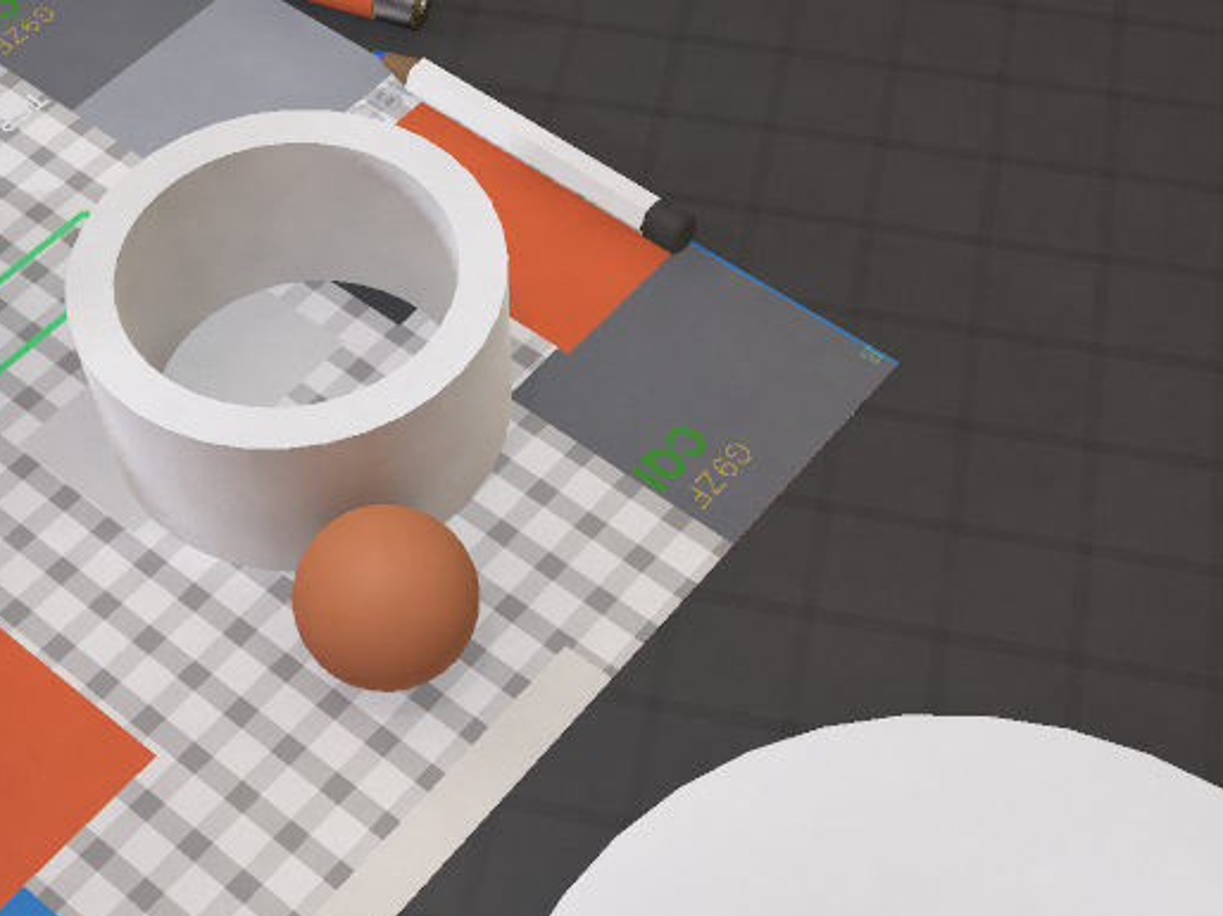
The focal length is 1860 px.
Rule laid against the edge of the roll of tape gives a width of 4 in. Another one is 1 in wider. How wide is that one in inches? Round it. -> 5 in
